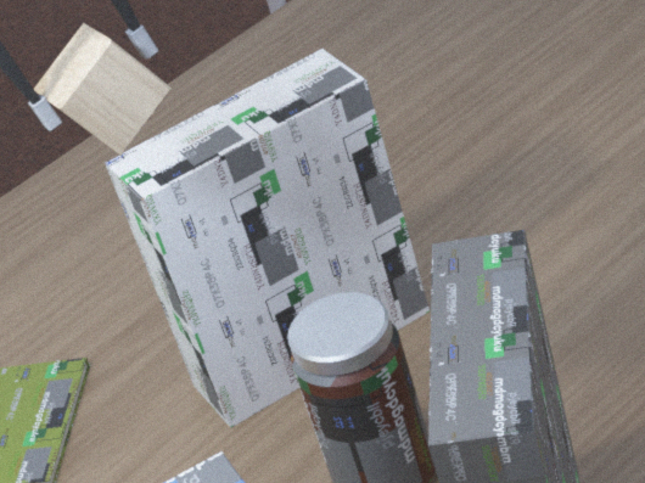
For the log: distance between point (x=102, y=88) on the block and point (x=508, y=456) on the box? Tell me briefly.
Estimated: 0.284m.
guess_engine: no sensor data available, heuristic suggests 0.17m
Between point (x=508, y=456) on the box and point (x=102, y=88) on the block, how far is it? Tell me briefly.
0.284m
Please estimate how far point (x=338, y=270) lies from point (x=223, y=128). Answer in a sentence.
I get 0.138m.
